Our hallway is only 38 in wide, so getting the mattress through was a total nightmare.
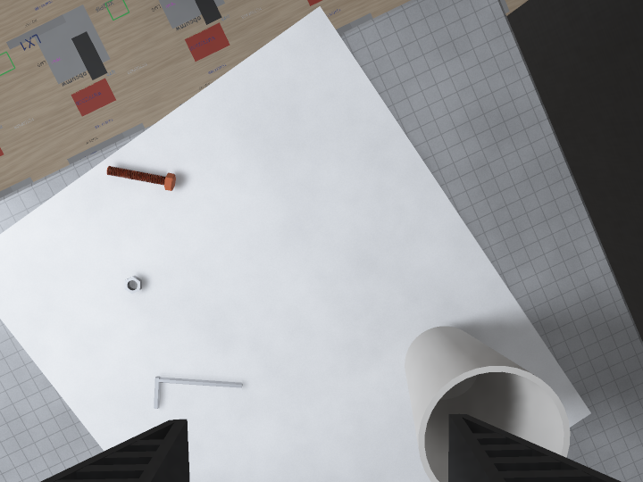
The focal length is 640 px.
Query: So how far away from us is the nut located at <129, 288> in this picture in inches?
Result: 16 in
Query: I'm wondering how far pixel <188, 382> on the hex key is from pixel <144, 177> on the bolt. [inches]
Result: 5.3 in
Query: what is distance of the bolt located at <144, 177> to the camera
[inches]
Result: 15.5 in
